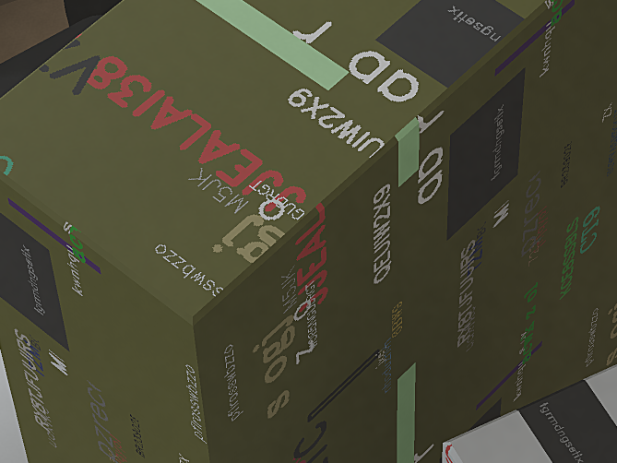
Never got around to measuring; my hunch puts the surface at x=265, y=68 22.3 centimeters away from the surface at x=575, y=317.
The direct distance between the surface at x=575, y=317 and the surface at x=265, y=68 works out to 12.7 centimeters.
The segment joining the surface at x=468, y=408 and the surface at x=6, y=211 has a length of 12.4 centimeters.
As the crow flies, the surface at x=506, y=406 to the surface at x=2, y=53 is 22.9 centimeters.
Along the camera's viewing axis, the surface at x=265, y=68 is 37.1 centimeters out.
